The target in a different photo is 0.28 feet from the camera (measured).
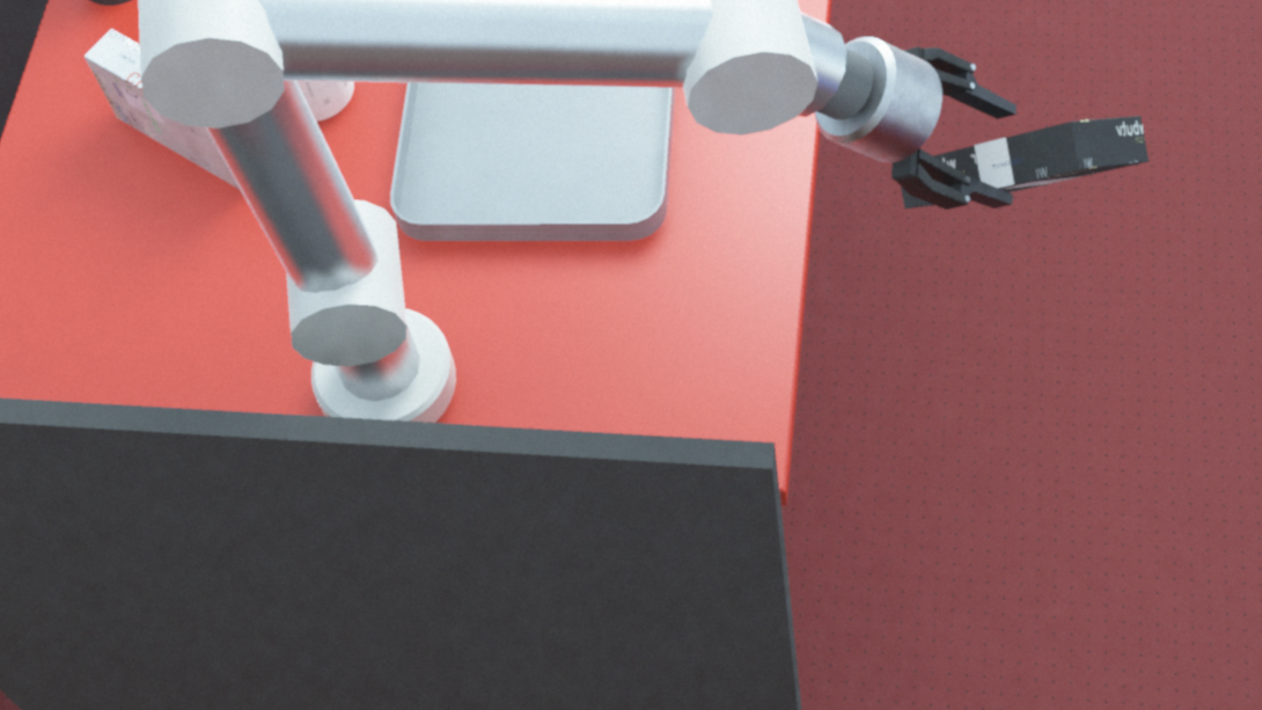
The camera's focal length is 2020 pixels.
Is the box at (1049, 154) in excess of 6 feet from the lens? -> Nope
